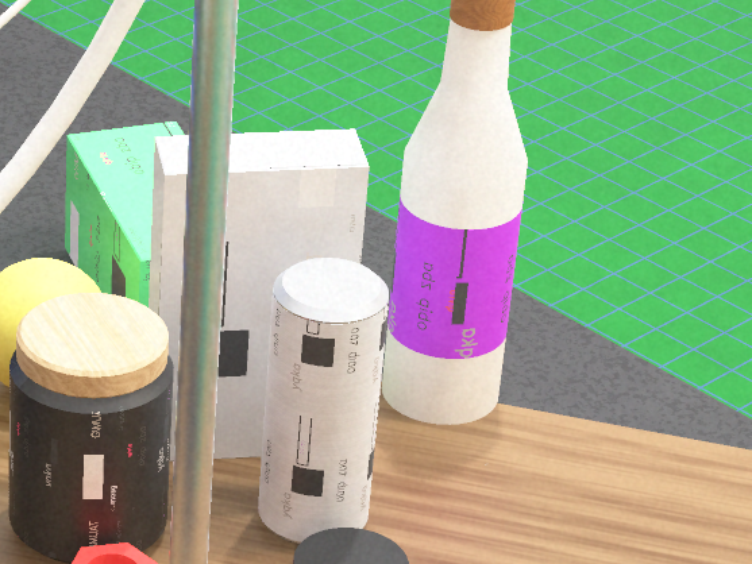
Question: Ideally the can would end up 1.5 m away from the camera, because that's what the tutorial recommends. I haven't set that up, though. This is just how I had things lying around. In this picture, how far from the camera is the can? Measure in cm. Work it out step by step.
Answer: Actual size ≈ 5.2 cm
Edge pixels: (266, 397), (378, 405)
Apparent size = √((378 - 266)² + (405 - 397)²) = 112 px
Focal length ≈ 2840 px
Distance from the camera = focal length × actual size / apparent size = 2840 × 5.2 / 112 = 131.9 cm
